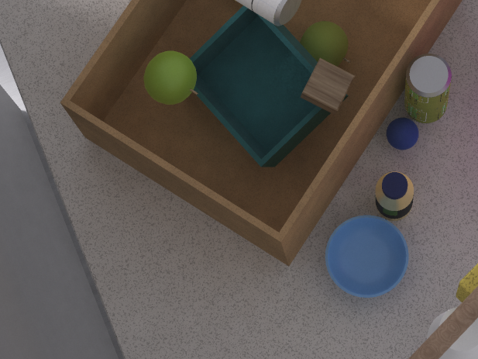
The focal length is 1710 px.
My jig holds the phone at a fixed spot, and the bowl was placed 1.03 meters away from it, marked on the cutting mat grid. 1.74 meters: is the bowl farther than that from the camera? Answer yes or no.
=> no
